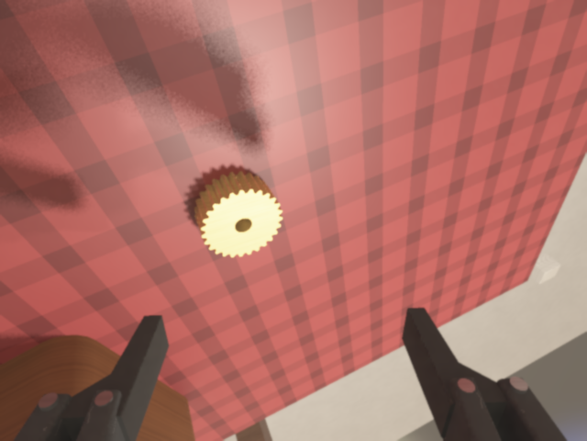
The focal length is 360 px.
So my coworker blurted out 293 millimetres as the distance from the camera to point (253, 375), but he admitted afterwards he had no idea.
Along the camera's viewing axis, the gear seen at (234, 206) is 183 millimetres out.
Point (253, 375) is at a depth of 328 millimetres.
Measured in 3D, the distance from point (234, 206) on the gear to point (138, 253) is 63 millimetres.
